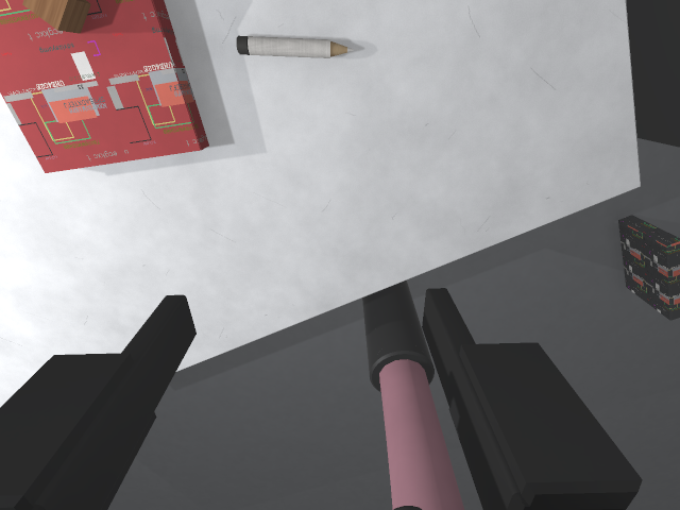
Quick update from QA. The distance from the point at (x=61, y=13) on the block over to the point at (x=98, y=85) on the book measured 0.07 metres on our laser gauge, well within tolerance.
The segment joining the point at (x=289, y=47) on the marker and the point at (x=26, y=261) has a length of 0.509 metres.
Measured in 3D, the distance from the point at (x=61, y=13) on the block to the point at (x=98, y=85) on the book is 0.07 metres.
